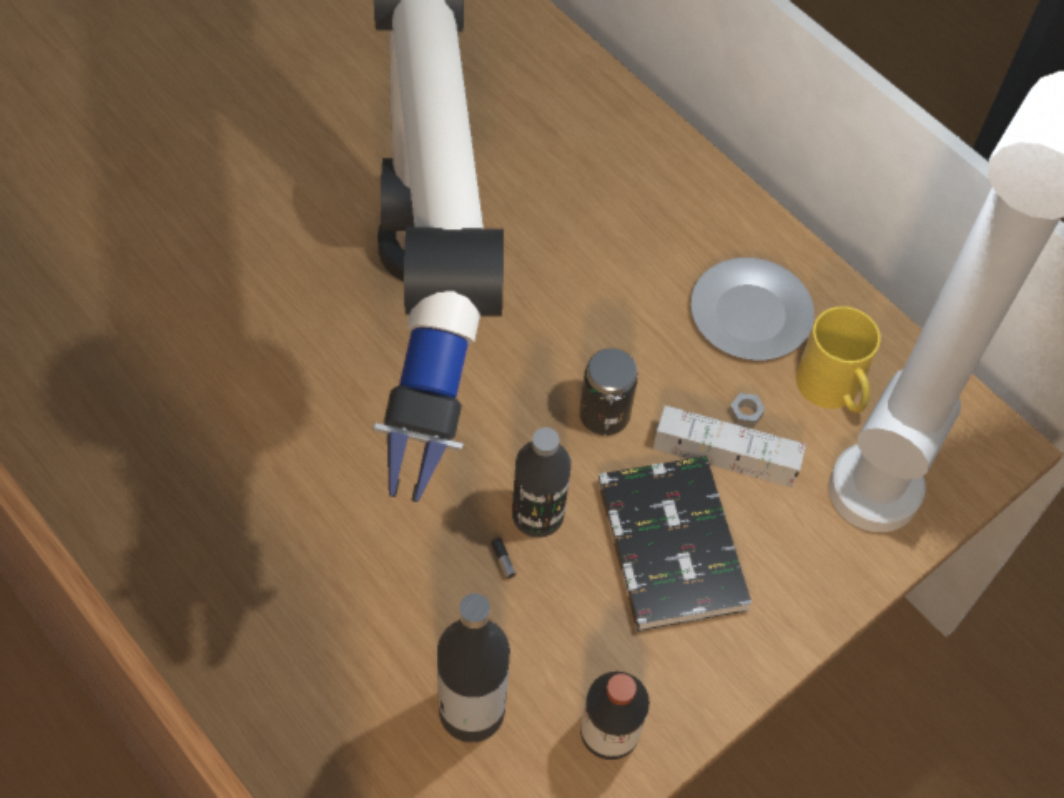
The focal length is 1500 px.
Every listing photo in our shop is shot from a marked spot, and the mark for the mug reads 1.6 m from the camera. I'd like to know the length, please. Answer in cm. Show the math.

Depth ≈ 160.0 cm (given)
Endpoints: (828, 408), (847, 309)
Size in pixels = √((847 - 828)² + (408 - 309)²) = 101 px
Real size = depth × size in pixels / focal length = 160.0 × 101 / 1500 = 10.8 cm
